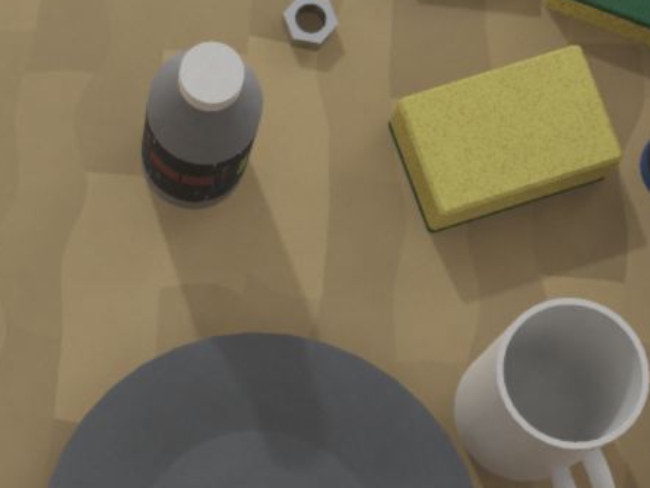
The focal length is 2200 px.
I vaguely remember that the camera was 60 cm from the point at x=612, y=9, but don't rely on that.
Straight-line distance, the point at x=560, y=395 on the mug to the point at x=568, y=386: 0.7 cm.
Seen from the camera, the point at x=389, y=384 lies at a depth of 112.9 cm.
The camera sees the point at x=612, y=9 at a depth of 118.3 cm.
